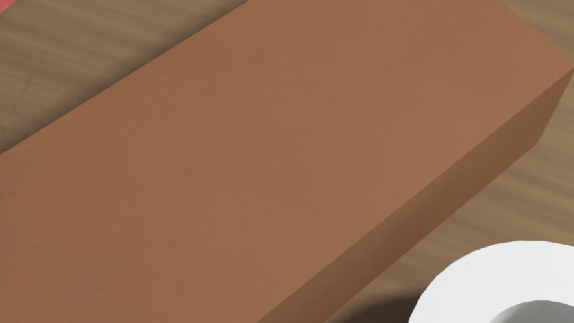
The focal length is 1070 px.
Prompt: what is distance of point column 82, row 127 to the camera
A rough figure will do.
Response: 21 cm

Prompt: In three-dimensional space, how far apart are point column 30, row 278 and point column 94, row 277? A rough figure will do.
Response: 1 cm

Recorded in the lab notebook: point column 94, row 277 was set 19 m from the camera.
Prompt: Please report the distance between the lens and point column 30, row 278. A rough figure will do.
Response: 19 cm

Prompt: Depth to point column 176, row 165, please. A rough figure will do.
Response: 21 cm

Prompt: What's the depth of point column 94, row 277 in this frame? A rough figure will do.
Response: 19 m can't be right. It looks like about 19 cm.

